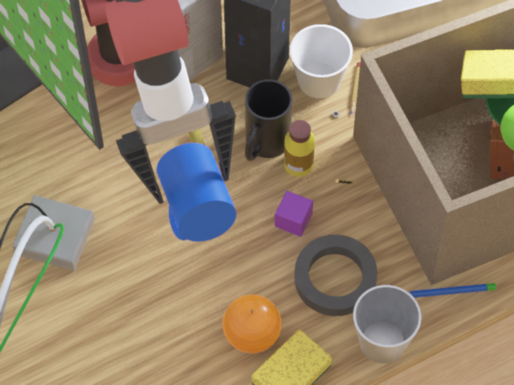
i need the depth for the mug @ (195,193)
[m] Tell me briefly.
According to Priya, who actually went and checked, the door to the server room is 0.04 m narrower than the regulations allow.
The camera sees the mug @ (195,193) at a depth of 1.97 m.
